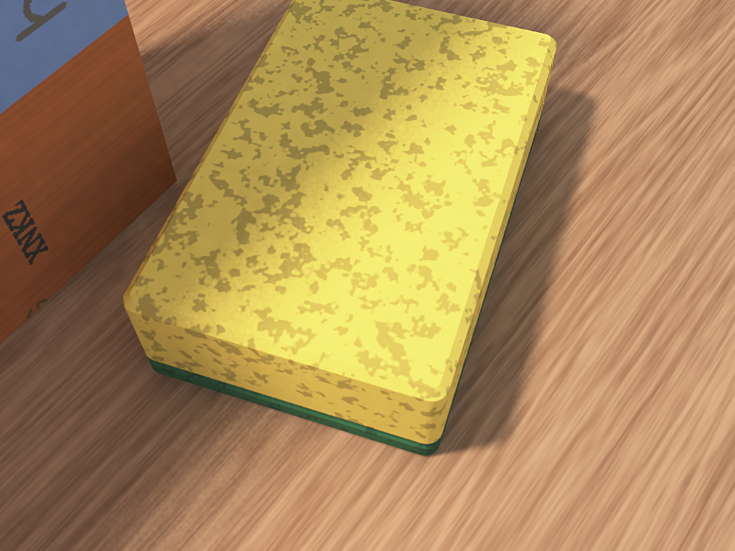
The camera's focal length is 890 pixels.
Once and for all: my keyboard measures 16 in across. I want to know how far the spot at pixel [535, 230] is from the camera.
9 in from the camera.
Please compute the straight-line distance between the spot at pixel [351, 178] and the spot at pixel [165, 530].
Straight line: 4 in.
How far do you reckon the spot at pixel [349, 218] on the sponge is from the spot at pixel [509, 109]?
I'd say 2 in.
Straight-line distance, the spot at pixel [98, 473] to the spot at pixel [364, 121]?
Close to 4 in.
